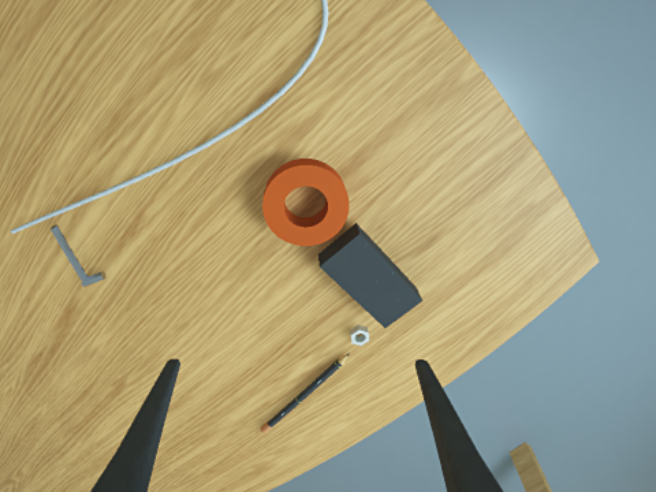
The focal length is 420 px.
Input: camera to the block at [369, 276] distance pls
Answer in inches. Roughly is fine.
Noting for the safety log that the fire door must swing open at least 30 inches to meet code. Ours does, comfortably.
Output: 13 inches.
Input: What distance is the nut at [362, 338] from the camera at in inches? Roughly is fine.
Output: That's 15 inches.
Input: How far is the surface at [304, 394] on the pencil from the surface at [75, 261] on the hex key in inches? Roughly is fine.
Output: ~10 inches
